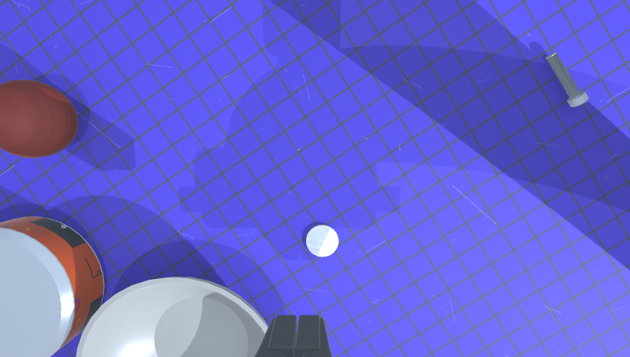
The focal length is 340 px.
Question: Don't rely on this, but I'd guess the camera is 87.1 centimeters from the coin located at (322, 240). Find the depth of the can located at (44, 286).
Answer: 18.8 centimeters

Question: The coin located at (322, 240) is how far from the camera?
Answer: 21.4 centimeters

